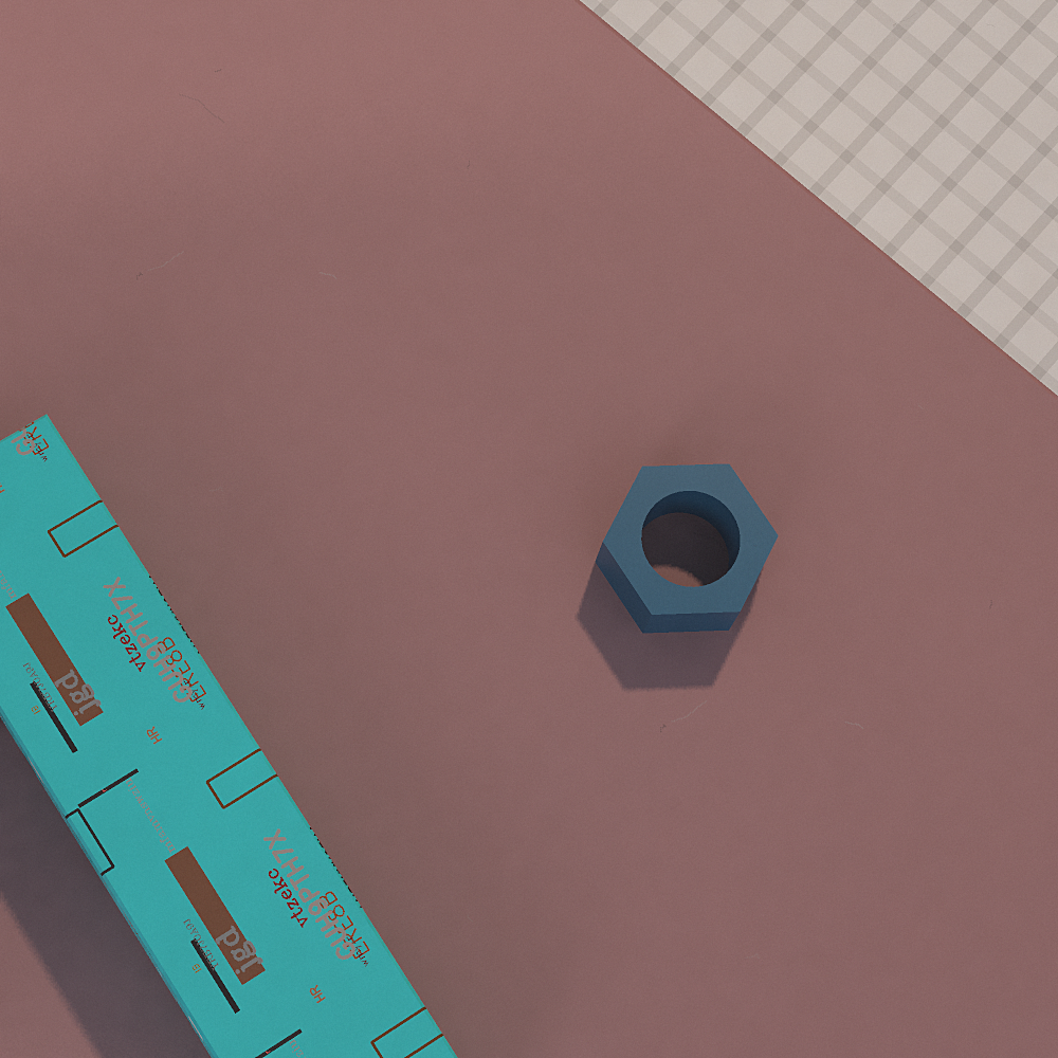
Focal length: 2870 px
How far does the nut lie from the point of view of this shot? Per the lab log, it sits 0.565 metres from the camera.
0.565 metres.

